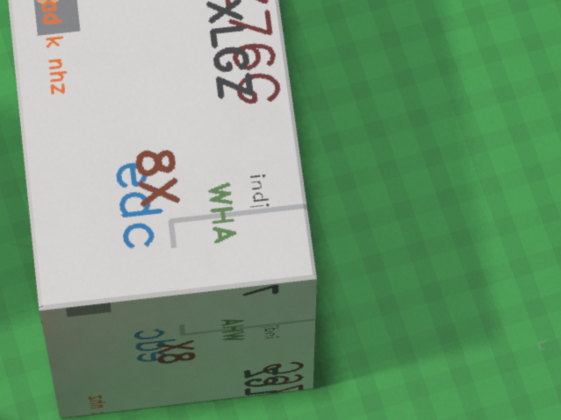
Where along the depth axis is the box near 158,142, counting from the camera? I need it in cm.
Maybe 68 centimeters.

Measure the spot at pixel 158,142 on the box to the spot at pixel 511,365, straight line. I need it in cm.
The distance is about 11.1 centimeters.

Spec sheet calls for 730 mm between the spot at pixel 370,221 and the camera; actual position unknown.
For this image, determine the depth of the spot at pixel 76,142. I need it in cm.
I'd say 68 centimeters.

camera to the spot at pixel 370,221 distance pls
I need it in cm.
The spot at pixel 370,221 sits about 75 centimeters away.

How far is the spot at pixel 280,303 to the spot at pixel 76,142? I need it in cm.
Close to 5.6 centimeters.

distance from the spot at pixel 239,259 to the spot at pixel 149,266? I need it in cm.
That's roughly 1.9 centimeters.

